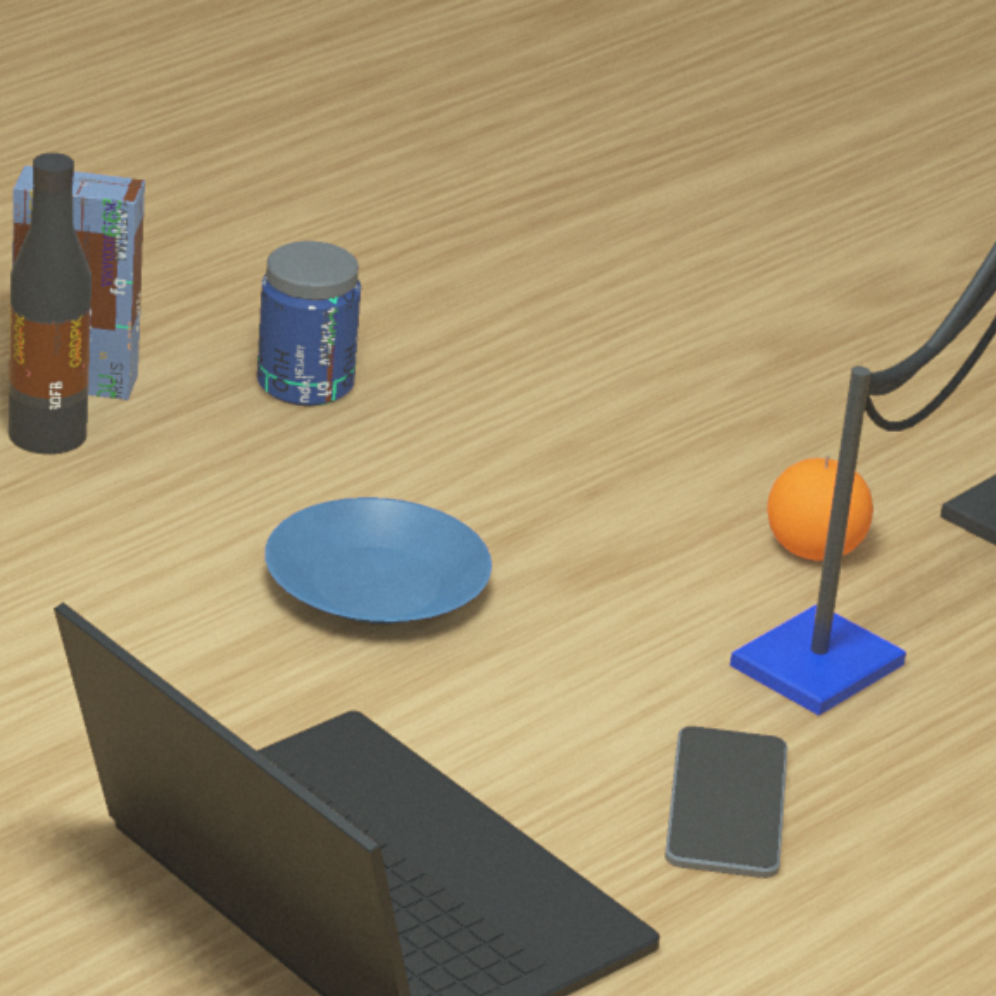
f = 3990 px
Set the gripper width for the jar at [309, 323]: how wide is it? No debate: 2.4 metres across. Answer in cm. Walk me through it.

2.4 metres can't be right, so I'll go by the picture.
Depth ≈ 305.0 cm
Edges: (259, 320), (357, 326)
Size in pixels = √((357 − 259)² + (326 − 320)²) = 98 px
Real size = depth × size in pixels / focal length = 305.0 × 98 / 3990 = 7.5 cm
